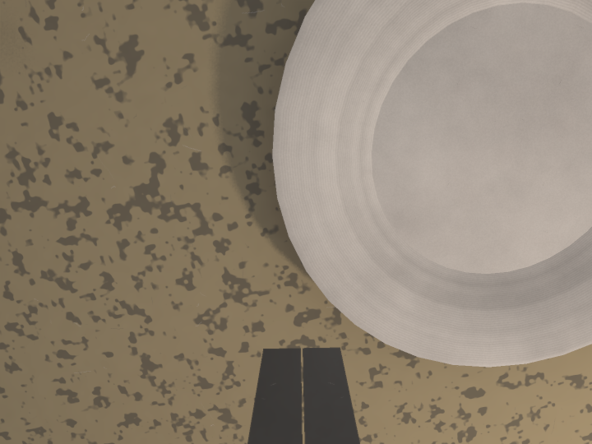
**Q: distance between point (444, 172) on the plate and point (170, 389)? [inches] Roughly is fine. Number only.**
8

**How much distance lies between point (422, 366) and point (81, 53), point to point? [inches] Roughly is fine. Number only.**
10

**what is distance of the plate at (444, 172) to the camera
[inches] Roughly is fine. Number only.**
7

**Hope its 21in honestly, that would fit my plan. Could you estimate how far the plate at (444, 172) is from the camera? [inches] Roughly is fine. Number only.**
7

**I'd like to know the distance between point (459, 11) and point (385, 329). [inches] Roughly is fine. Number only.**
6

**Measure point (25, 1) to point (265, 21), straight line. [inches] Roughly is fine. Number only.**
5

